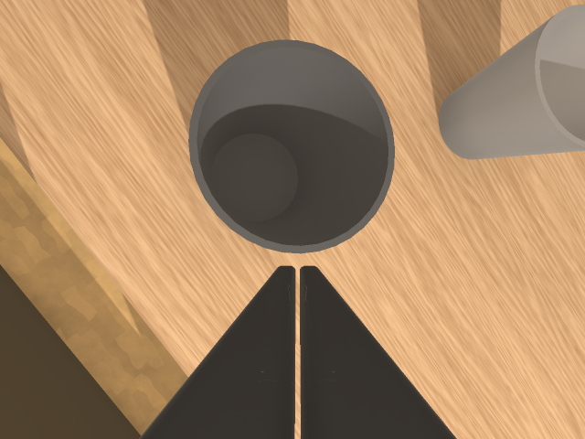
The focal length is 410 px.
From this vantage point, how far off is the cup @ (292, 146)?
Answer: About 246 millimetres.
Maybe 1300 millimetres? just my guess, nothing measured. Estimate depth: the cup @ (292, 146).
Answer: About 246 millimetres.
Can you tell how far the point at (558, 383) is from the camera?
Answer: About 307 millimetres.
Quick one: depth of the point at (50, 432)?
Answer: About 699 millimetres.
